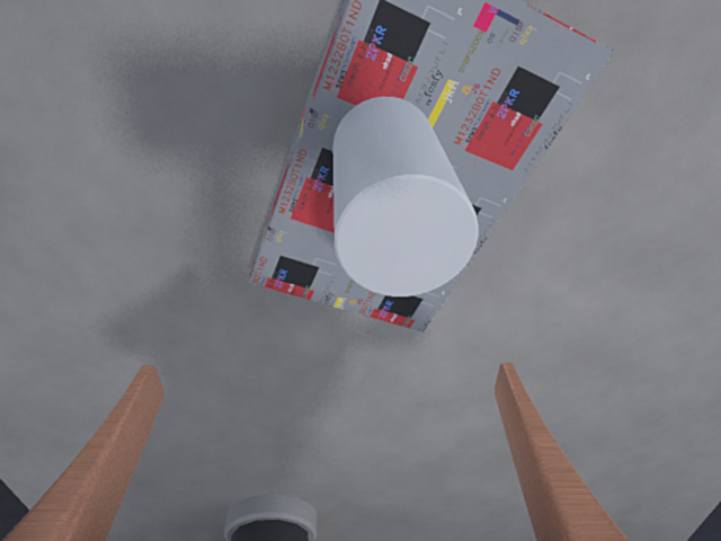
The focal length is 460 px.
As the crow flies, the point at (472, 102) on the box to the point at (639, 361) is 27.4 centimetres.
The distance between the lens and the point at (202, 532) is 47.9 centimetres.
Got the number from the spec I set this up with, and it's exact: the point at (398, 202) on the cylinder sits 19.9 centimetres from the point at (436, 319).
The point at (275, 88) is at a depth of 22.2 centimetres.
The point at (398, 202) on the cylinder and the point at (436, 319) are 19.9 centimetres apart.
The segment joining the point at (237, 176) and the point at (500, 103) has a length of 13.8 centimetres.
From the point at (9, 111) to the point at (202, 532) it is 43.3 centimetres.
